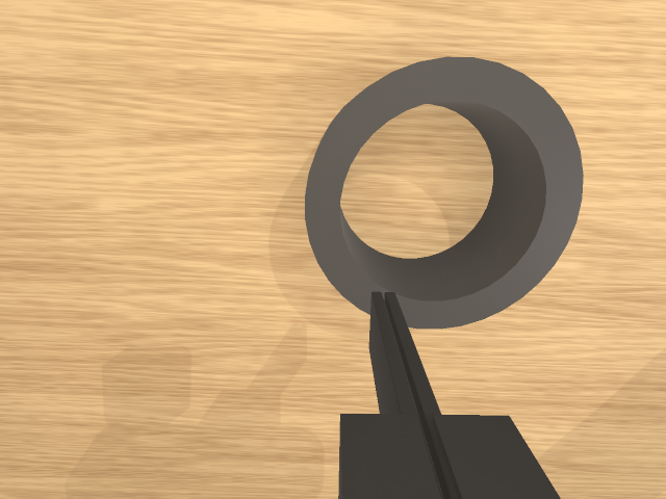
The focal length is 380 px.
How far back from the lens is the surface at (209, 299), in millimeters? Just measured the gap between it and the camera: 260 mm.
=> 260 millimeters
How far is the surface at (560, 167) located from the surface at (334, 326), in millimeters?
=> 169 millimeters
